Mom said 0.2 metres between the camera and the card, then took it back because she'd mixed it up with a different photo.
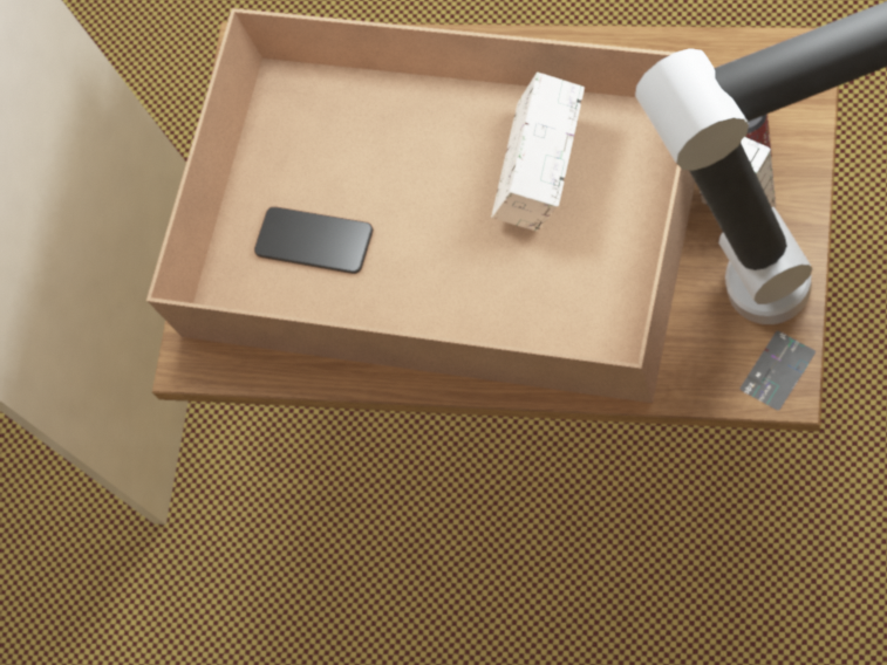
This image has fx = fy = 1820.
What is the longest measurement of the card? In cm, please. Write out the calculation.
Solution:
Distance from the camera ~ 213.8 cm
Edges: (759, 400), (796, 340)
Size in the image = sqrt((796 - 759)**2 + (400 - 340)**2) = 70 px
True size = distance from the camera * size in the image / focal length = 213.8 * 70 / 1820 = 8.2 cm
